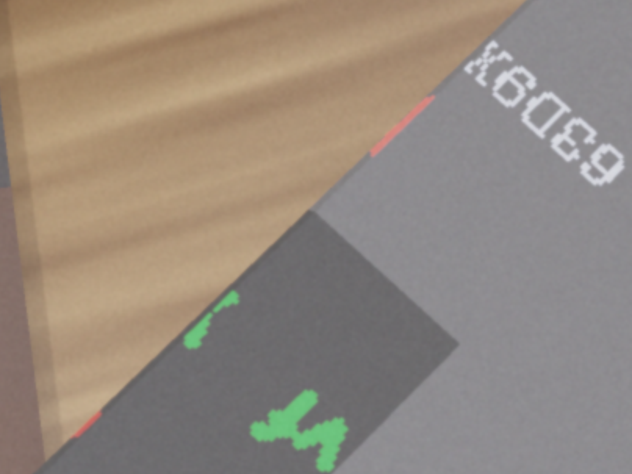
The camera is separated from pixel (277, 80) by 36.4 cm.
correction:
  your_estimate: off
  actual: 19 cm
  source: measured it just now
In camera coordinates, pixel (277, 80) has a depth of 19 cm.
